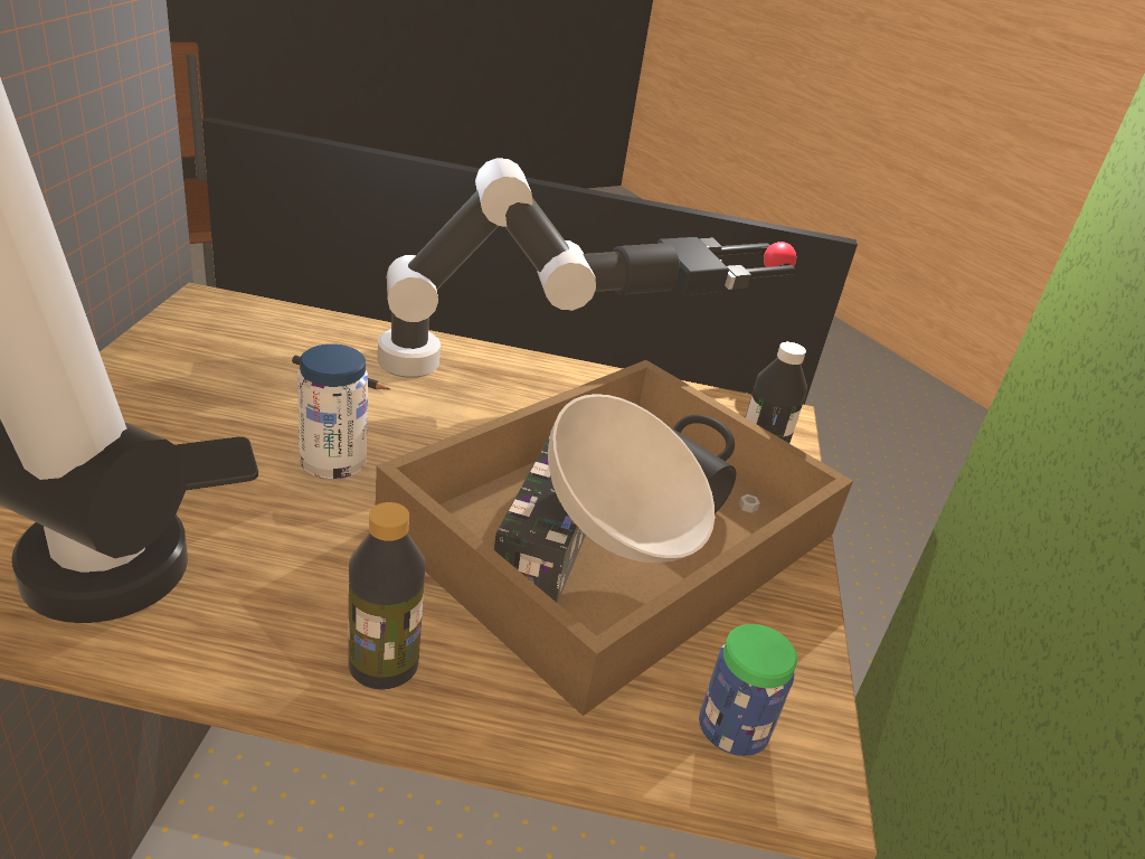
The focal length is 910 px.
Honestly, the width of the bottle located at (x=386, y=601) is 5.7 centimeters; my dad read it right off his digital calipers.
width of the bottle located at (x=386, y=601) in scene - 5.7 centimeters
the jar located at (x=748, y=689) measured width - 5.8 centimeters
